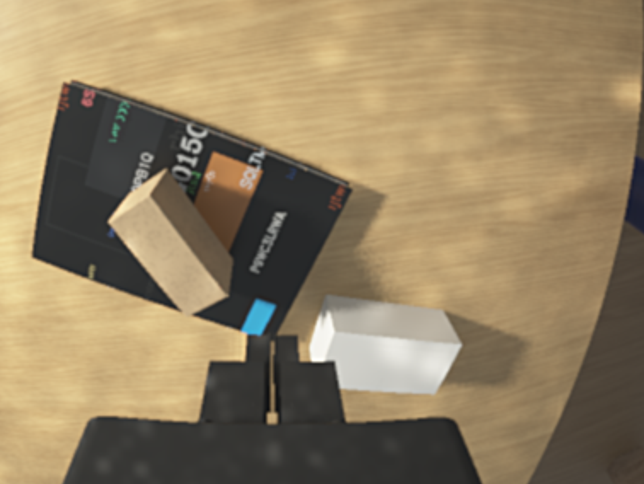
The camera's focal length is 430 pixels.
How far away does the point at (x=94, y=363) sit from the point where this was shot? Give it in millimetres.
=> 354mm
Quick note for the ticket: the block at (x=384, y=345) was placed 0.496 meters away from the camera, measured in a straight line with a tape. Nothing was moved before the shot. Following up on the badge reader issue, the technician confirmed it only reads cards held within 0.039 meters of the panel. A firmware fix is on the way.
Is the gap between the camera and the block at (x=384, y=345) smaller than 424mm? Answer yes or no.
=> no
